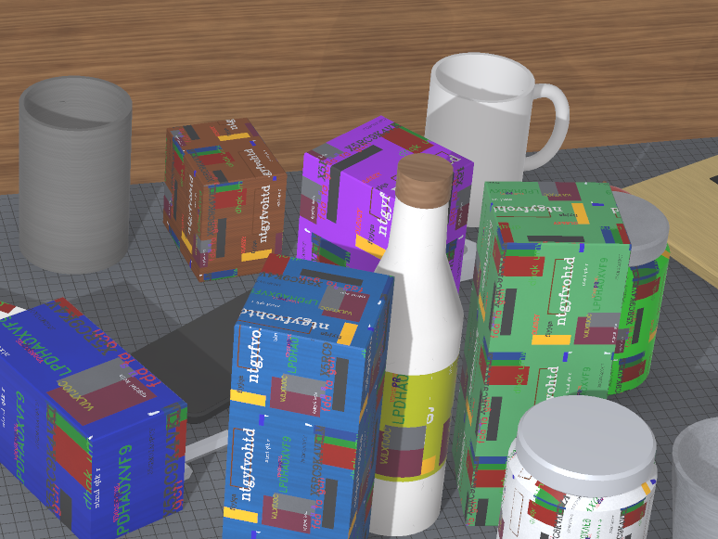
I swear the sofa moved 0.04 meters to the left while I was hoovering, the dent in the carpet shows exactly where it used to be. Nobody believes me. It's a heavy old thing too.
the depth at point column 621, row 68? about 3.49 meters
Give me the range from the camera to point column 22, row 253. about 1.58 meters
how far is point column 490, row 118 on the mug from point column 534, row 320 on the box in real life about 0.33 meters
